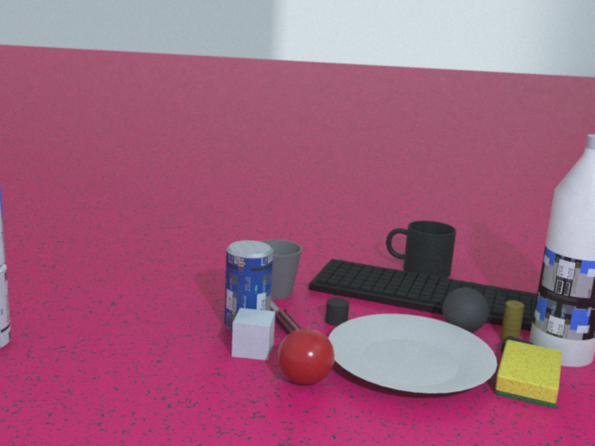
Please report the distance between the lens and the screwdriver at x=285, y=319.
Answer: ~1049 millimeters.
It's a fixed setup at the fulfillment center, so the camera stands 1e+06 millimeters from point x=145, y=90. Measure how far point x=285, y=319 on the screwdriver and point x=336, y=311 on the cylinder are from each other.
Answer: ~79 millimeters.
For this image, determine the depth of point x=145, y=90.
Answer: Roughly 3393 millimeters. The 1e+06 millimeters figure must have the wrong number or unit.
